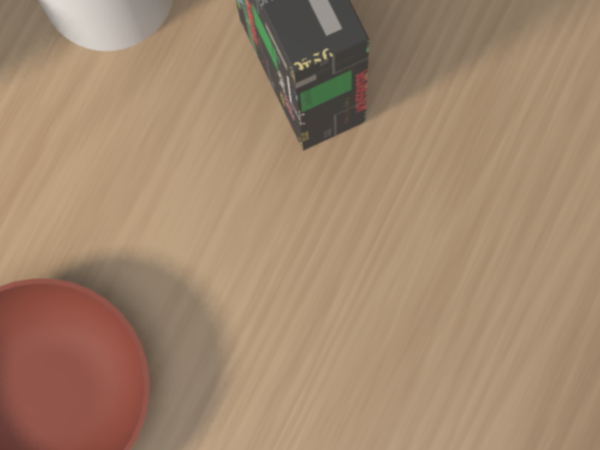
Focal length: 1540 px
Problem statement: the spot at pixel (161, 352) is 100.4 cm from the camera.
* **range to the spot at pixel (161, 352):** 100.4 cm
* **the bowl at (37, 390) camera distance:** 99.7 cm
